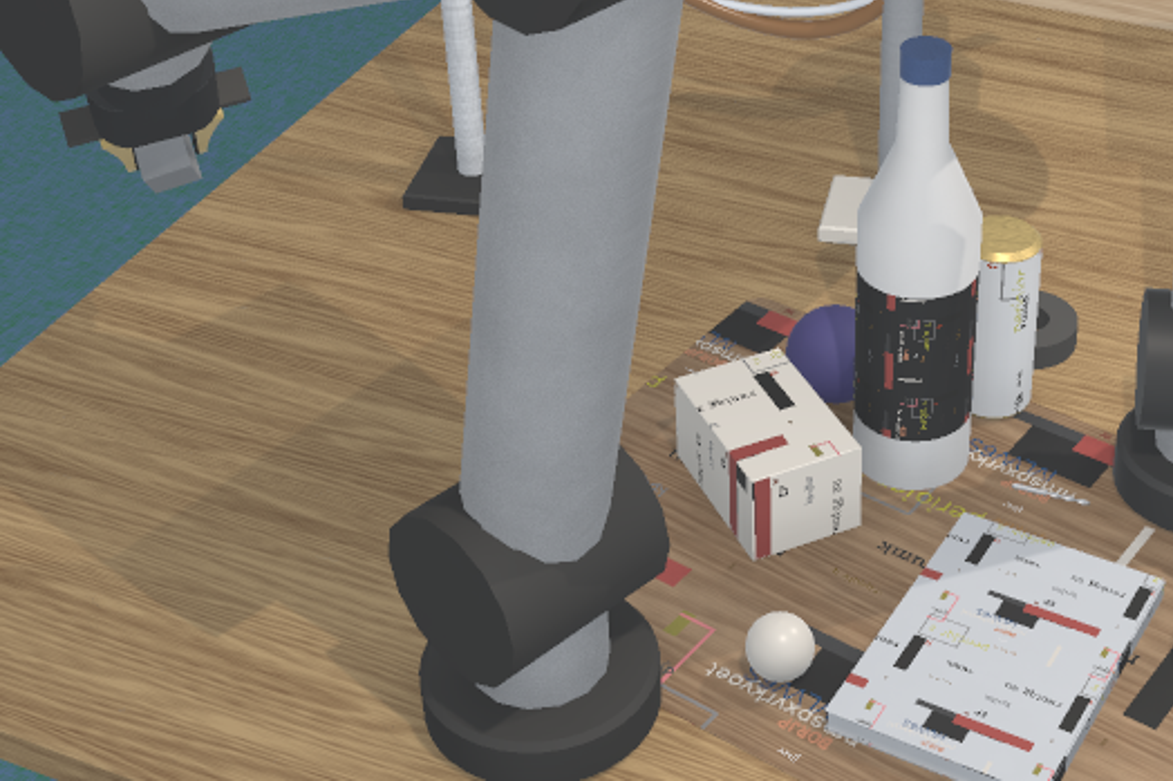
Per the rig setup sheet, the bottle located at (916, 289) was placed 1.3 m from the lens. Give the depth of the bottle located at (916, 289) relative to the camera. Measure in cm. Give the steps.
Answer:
Distance from the camera ≈ 130.0 cm (as stated)
No estimate is needed, so the answer is 130.0 cm.
